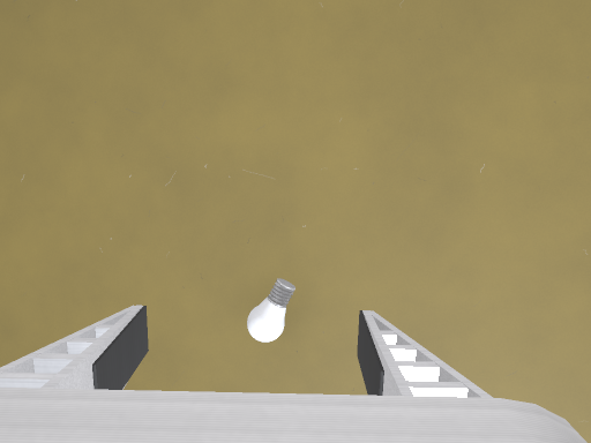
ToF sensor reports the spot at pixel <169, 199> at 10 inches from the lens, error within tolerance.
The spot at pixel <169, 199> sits 10 inches from the camera.
